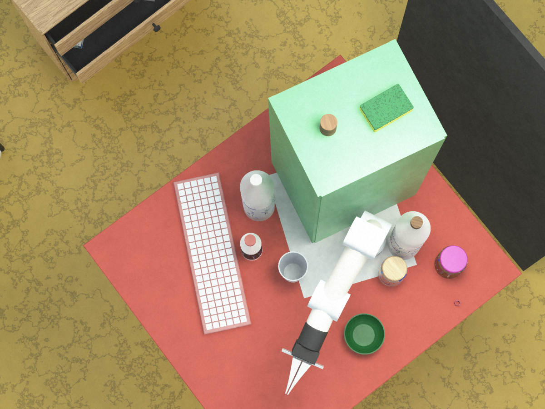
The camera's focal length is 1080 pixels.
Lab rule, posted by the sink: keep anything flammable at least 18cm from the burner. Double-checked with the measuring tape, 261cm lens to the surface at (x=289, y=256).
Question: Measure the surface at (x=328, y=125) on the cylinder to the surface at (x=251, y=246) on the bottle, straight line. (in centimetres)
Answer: 50cm

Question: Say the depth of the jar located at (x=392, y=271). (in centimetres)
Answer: 258cm

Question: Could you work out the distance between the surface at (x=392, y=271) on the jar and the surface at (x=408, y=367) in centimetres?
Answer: 97cm

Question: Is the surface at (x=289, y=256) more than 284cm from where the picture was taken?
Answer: no

